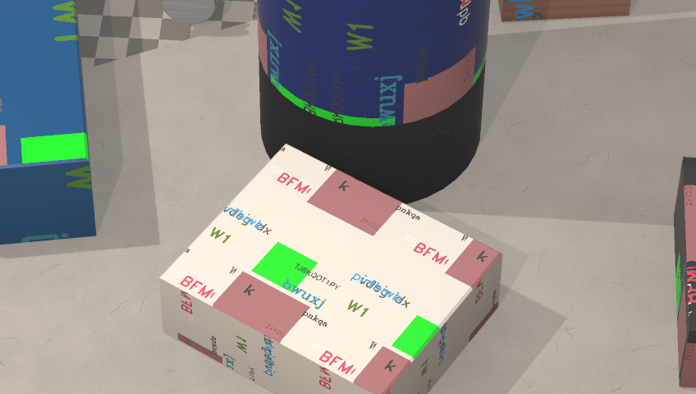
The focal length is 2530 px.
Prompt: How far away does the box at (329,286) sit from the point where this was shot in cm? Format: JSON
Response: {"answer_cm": 78.7}

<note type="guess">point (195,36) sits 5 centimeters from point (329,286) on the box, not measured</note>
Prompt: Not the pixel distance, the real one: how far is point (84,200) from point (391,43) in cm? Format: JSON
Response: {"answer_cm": 11.6}

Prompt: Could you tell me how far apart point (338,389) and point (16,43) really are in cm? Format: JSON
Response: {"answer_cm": 16.9}

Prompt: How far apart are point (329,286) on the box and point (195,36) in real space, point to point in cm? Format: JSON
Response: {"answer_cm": 15.1}

